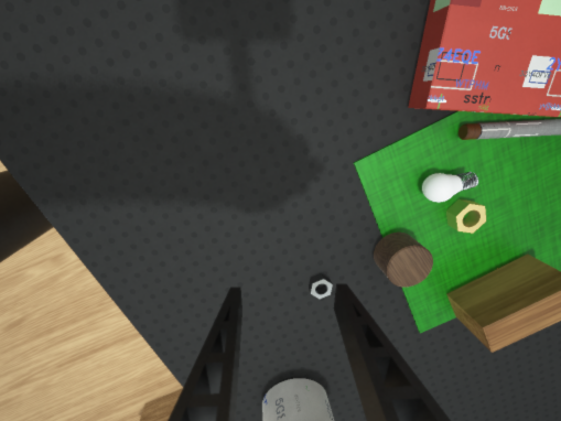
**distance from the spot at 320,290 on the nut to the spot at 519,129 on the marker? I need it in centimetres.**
21.2 cm

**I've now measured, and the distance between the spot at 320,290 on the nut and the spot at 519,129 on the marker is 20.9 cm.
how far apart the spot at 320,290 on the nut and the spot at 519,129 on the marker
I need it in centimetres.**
20.9 cm

